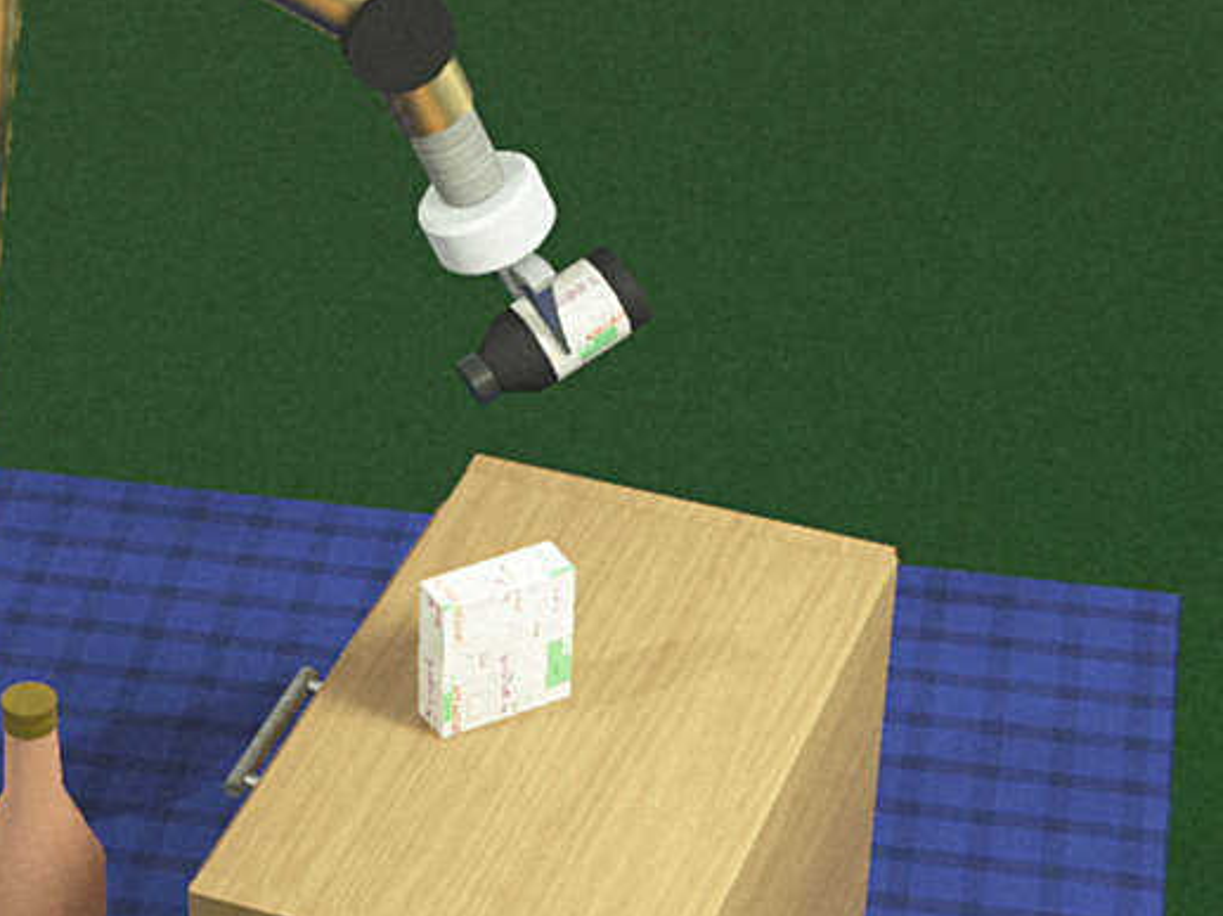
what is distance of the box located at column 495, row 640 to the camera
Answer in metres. 2.29
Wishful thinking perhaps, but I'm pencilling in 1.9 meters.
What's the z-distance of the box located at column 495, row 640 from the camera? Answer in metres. 2.29
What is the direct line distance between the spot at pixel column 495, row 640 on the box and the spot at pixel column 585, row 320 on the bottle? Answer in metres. 0.39
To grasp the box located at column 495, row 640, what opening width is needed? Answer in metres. 0.08
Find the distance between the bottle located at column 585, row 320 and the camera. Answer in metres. 2.62
